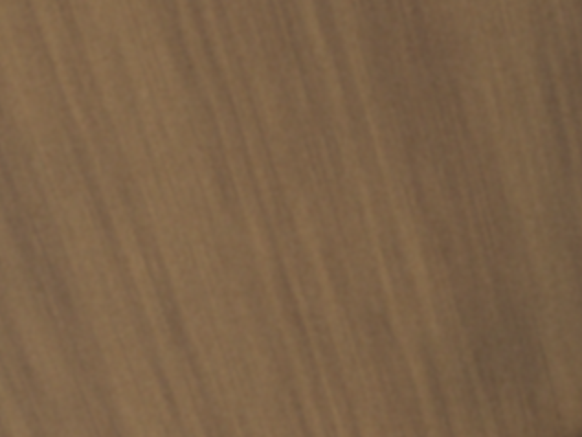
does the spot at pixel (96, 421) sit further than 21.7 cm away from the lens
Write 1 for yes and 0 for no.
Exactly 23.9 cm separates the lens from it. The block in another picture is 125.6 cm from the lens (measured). 1.
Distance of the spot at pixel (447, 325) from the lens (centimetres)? 23.1 cm.
